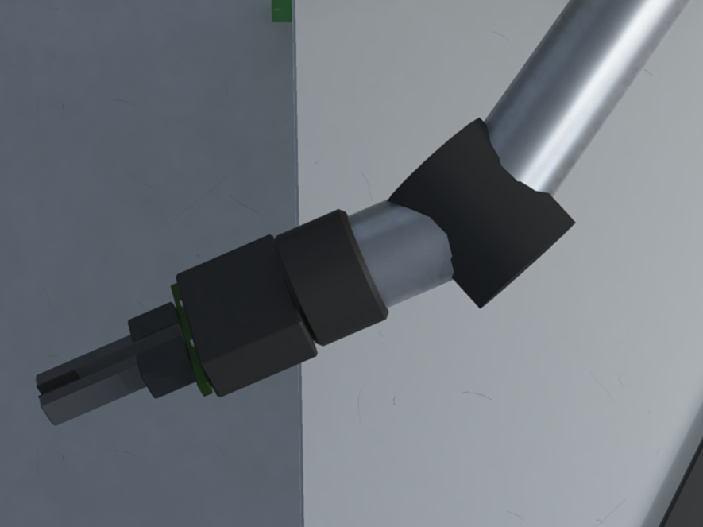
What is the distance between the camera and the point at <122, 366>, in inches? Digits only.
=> 47.1
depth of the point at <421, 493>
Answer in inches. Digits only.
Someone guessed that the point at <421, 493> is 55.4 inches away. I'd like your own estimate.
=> 58.6
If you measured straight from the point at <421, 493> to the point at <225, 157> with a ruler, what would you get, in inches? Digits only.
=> 34.3
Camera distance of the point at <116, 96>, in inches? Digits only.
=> 90.5
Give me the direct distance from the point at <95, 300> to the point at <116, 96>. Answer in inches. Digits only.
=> 8.8
